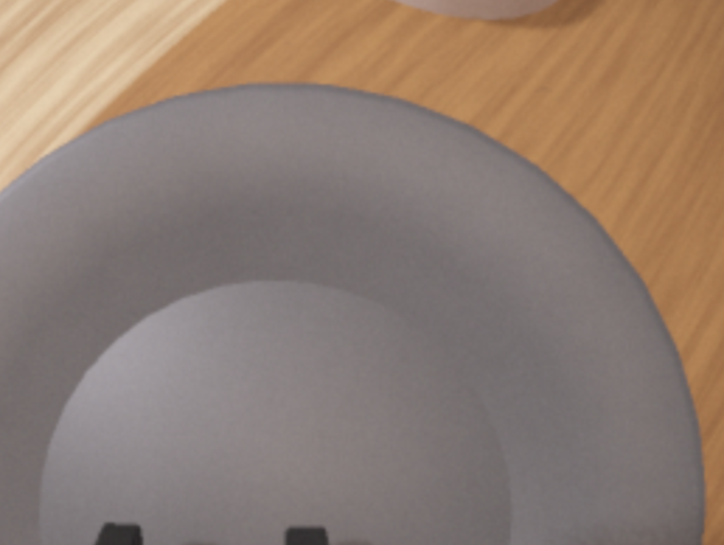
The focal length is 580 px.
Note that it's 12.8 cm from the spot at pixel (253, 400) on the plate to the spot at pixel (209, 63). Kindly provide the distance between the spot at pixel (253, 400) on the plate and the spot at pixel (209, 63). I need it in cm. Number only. 12.8
